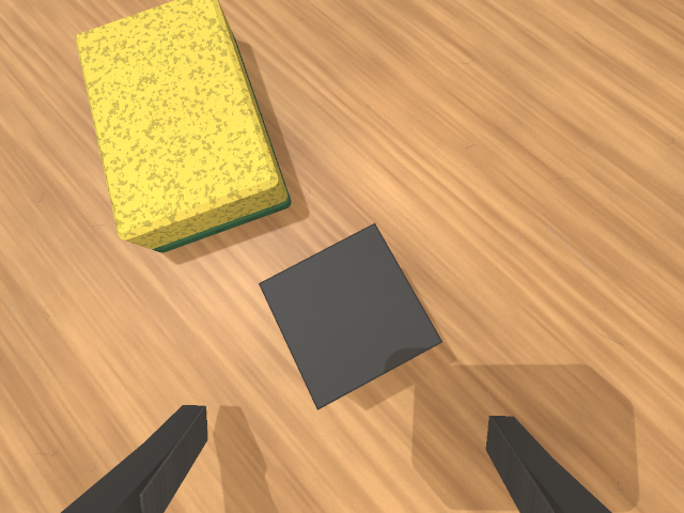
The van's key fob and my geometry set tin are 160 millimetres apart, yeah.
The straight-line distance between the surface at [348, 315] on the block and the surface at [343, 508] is 74 millimetres.
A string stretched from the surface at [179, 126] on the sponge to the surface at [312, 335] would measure 88 millimetres.
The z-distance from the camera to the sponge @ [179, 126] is 115 millimetres.
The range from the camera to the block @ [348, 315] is 87 millimetres.
